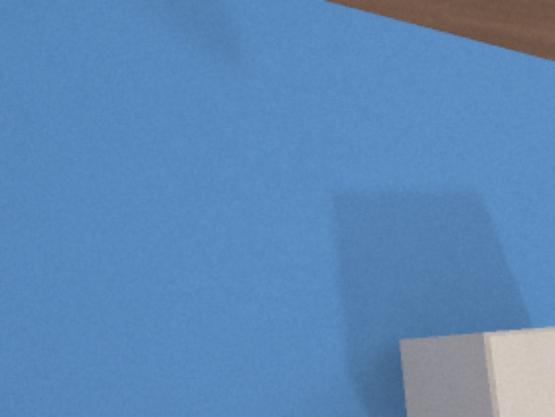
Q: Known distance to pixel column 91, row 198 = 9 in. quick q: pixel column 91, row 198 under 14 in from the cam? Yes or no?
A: Yes
